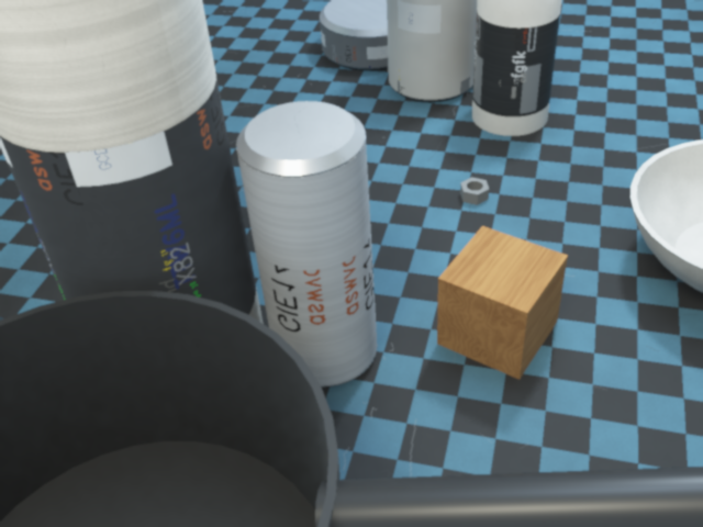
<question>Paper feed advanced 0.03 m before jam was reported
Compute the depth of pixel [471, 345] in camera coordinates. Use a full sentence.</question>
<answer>The distance from the camera to pixel [471, 345] is 0.4 m.</answer>
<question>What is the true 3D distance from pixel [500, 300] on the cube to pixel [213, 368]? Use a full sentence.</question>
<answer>From pixel [500, 300] on the cube to pixel [213, 368] it is 0.13 m.</answer>
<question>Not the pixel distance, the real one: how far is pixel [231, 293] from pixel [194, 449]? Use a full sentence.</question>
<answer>The Euclidean distance from pixel [231, 293] to pixel [194, 449] measures 0.07 m.</answer>
